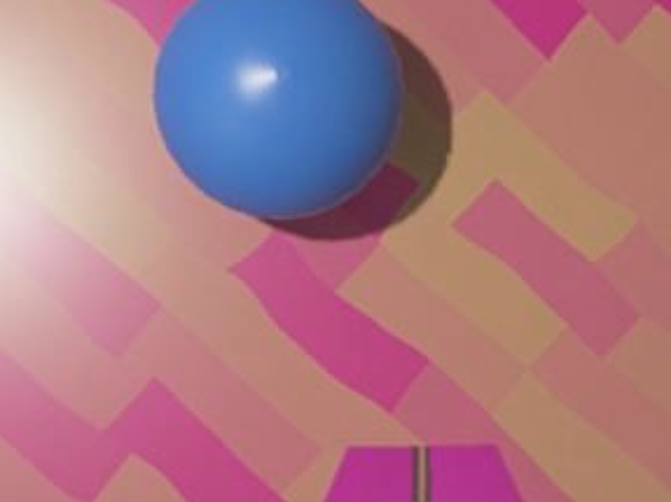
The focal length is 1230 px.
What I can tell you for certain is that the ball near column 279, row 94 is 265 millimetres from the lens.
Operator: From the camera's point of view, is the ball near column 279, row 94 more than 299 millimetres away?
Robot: Nope.
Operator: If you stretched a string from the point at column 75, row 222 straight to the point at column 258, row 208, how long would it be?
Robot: Approximately 60 millimetres.
